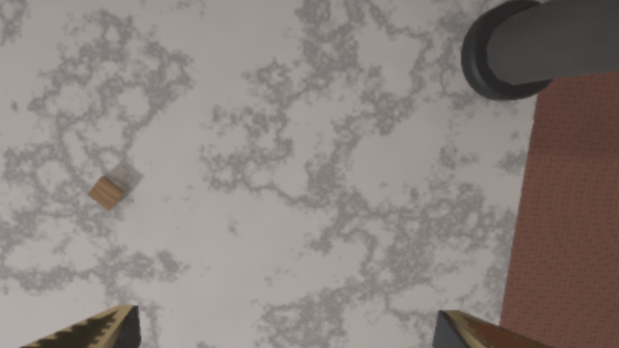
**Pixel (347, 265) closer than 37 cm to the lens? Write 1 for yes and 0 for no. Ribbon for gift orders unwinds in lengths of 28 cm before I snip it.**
0

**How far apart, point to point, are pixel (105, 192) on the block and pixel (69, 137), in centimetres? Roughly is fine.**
7

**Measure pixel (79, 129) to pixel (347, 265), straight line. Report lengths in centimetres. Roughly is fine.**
30

